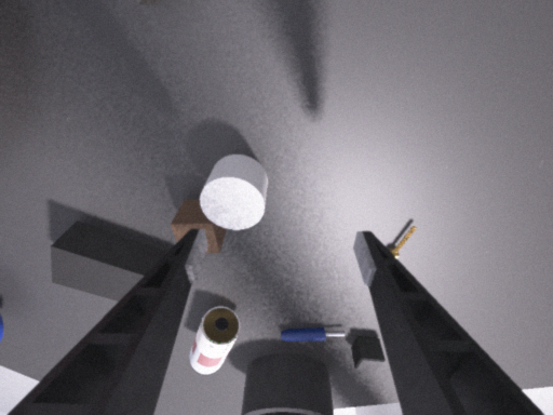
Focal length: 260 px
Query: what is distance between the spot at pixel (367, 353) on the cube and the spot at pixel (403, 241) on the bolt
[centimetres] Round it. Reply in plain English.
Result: Around 13 centimeters, point to point.
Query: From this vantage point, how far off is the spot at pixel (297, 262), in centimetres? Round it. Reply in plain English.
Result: About 19 centimeters from the camera.
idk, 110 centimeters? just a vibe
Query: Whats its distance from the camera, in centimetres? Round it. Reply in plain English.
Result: 19 centimeters.
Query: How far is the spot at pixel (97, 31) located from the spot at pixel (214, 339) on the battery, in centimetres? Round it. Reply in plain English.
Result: Around 20 centimeters.
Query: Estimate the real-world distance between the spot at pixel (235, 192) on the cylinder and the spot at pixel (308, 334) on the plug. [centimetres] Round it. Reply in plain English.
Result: The distance is about 17 centimeters.
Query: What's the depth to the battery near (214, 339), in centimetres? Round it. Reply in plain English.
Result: 20 centimeters, roughly.
